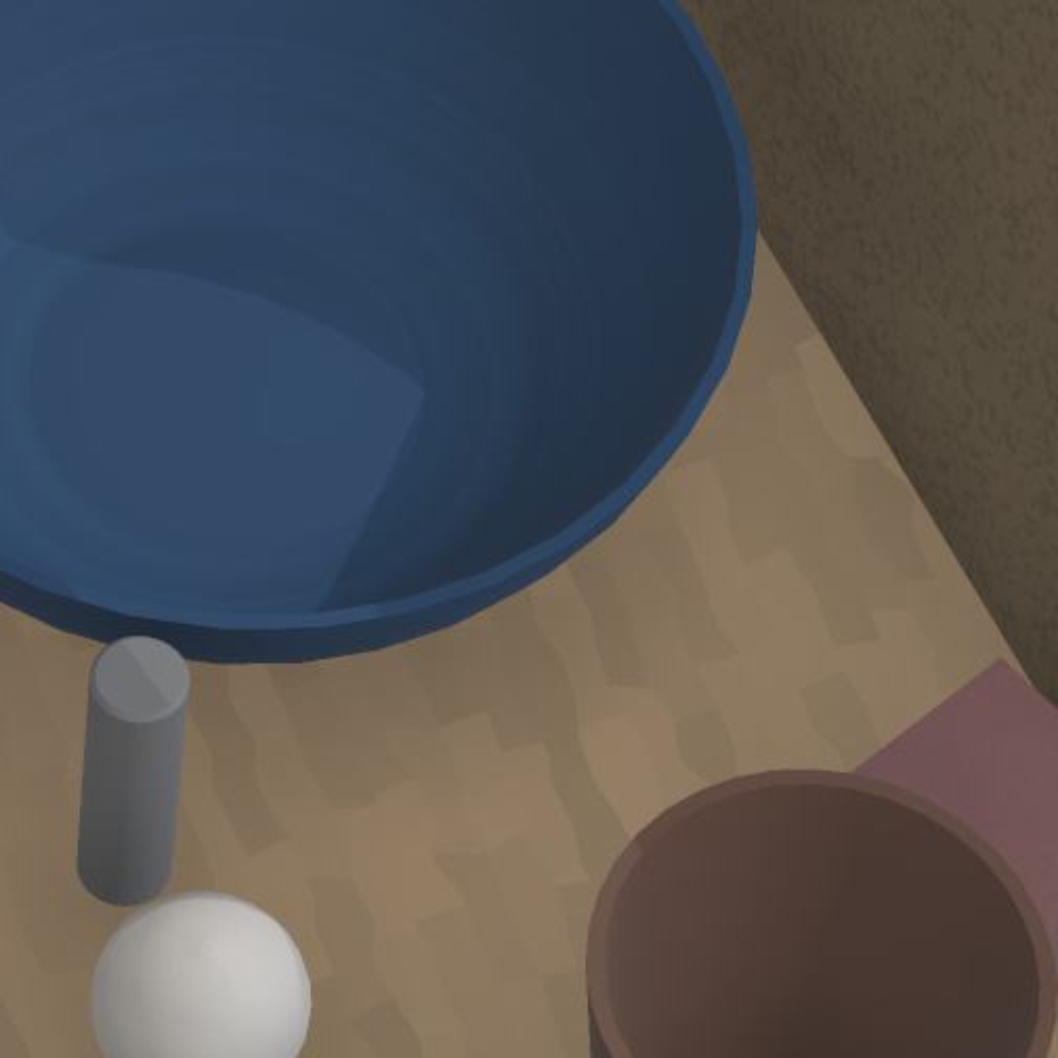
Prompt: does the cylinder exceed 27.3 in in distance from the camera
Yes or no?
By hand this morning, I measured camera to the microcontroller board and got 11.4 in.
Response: yes

